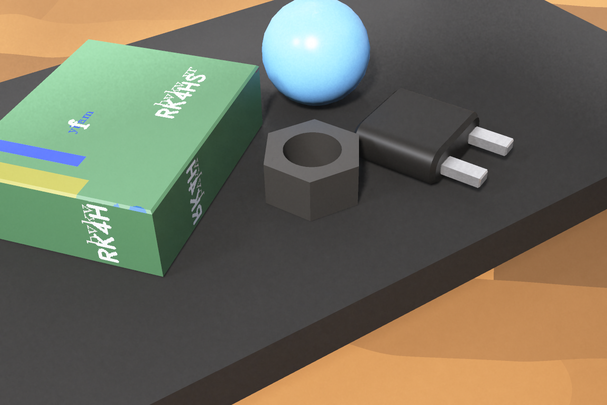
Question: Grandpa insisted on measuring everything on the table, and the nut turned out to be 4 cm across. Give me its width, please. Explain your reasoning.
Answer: Physical size = 4.0 cm (as stated)
No estimate is needed, so the answer is 4.0 cm.
